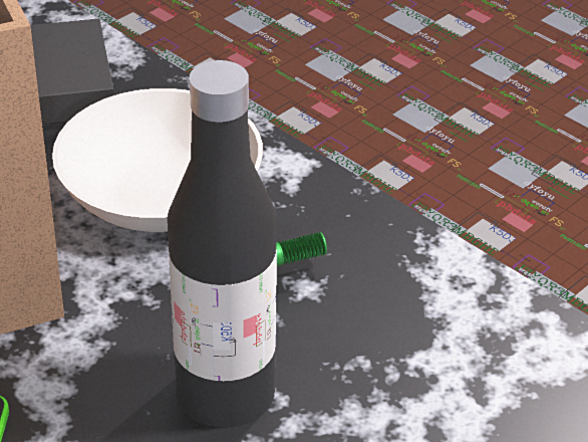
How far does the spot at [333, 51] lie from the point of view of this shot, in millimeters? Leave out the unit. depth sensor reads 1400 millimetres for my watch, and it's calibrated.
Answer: 2730
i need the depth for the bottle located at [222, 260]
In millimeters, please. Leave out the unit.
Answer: 809
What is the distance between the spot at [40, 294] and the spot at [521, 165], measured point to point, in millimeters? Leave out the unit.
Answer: 1638
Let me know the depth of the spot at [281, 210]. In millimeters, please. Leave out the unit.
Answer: 1047
